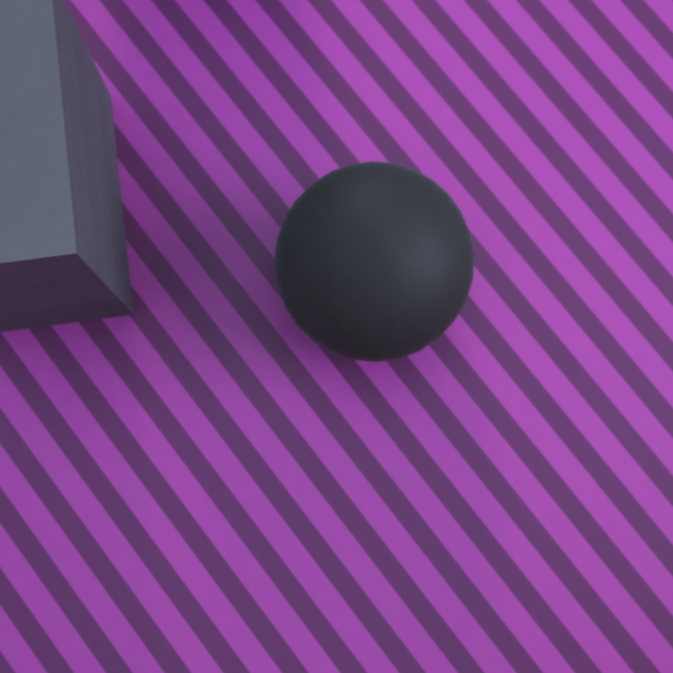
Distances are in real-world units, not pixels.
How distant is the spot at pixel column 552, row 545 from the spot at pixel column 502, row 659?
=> 2.8 centimetres
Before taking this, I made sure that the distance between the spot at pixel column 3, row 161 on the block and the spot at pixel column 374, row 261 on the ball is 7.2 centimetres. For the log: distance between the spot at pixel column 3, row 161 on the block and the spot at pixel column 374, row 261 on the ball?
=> 7.2 centimetres
